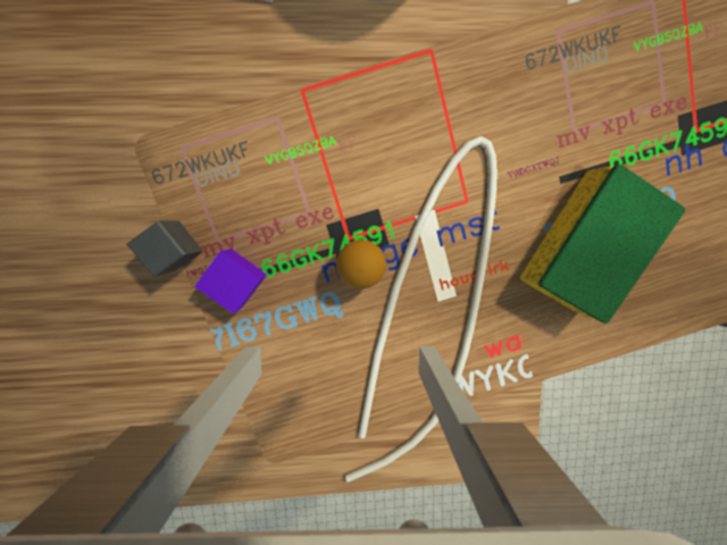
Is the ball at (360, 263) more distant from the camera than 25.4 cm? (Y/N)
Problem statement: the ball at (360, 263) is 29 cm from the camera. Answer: Y
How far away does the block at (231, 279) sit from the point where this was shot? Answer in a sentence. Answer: That's 30.8 cm.
